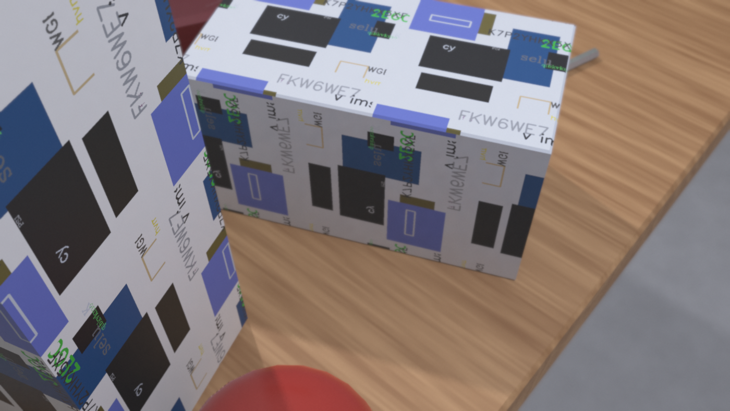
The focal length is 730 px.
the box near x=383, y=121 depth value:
9.5 in
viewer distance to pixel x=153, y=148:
7.1 in
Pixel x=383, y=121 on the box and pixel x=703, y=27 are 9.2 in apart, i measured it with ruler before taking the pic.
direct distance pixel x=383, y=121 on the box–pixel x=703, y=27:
9.2 in
